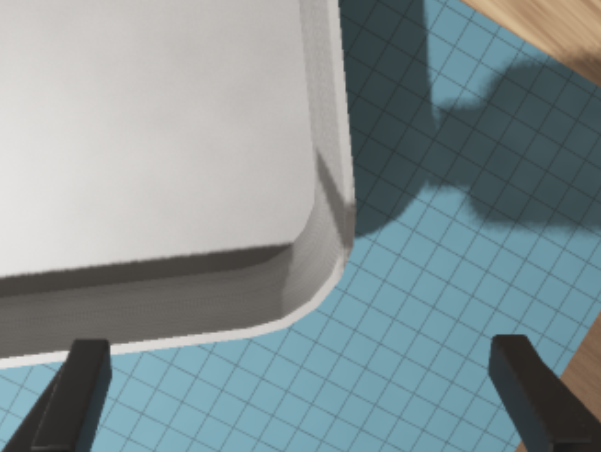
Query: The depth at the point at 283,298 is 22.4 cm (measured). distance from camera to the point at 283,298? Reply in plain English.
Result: 22.4 cm.
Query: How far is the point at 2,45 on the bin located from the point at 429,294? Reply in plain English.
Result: 18.1 cm
